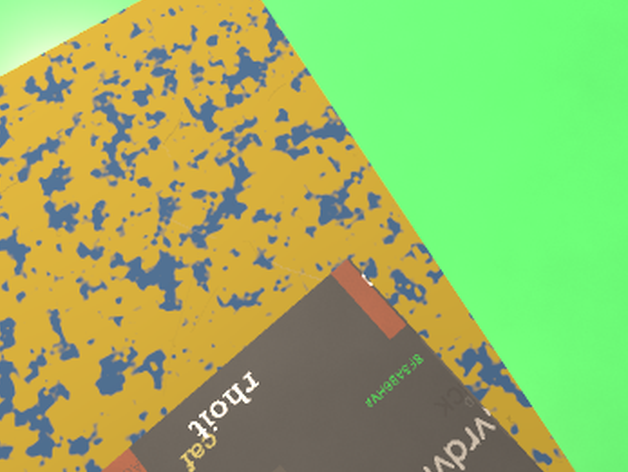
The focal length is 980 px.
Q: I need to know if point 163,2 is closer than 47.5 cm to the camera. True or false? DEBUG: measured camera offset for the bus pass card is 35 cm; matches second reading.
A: True
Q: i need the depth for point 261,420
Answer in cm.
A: 30.4 cm
